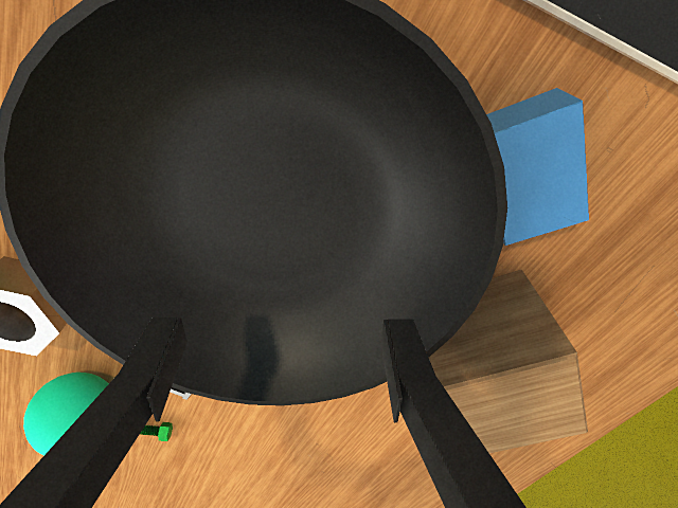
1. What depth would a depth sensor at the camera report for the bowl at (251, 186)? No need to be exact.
16 centimetres
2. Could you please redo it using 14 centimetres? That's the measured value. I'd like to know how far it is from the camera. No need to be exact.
14 centimetres
